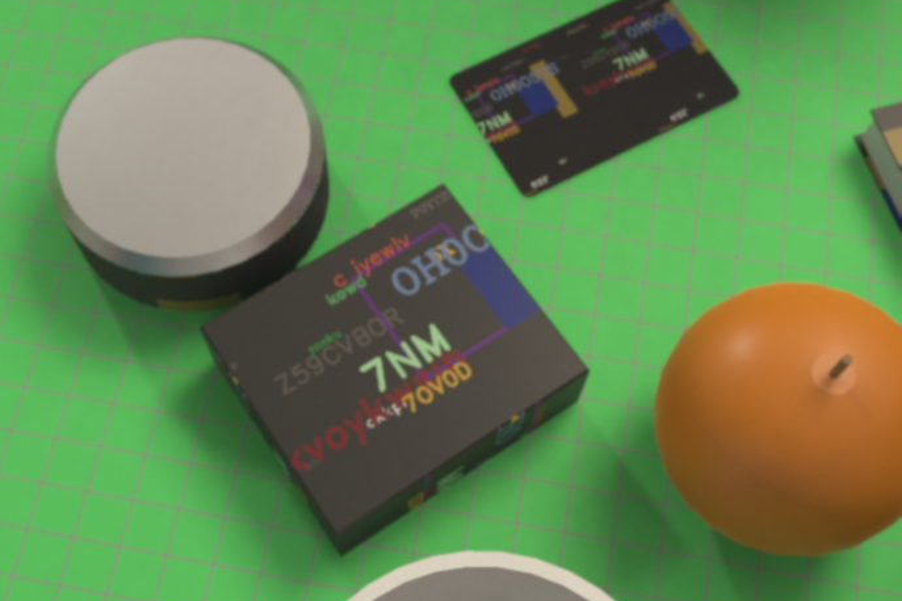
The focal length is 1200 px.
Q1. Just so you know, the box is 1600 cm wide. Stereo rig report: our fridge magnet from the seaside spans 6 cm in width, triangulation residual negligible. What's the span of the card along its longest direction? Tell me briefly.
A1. My estimate is 8.5 cm.

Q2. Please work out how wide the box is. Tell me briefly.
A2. It looks closer to 8.7 cm, so I'd double-check that 1600 cm.

